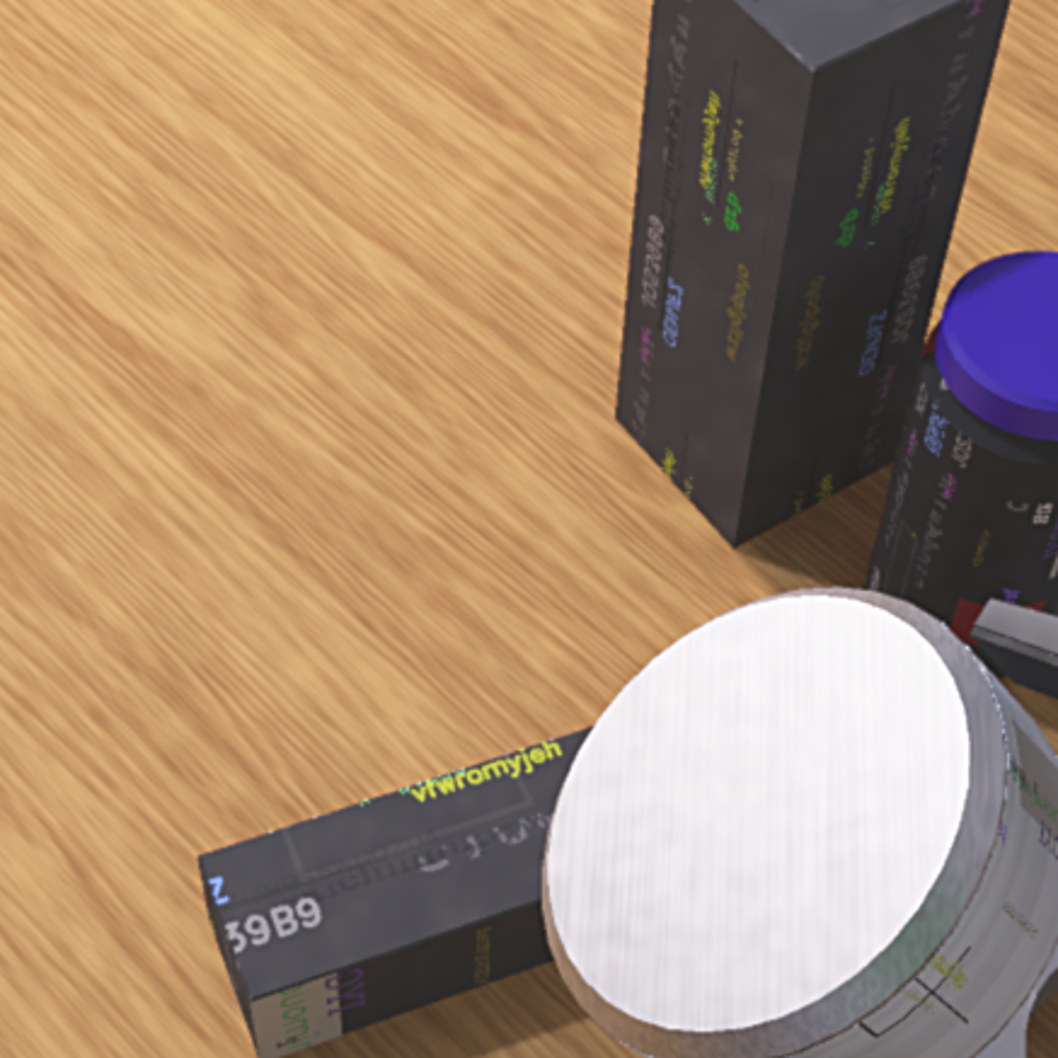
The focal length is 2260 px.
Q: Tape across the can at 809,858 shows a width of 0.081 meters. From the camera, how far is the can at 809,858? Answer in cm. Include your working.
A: Actual size: about 8.1 cm (your figure)
Opposite edges: (628, 1045), (995, 679)
Size in the image = sqrt((995 - 628)^2 + (1045 - 679)^2) = 518 px
Depth = focal length * actual size / size in the image = 2260 * 8.1 / 518 = 35.3 cm
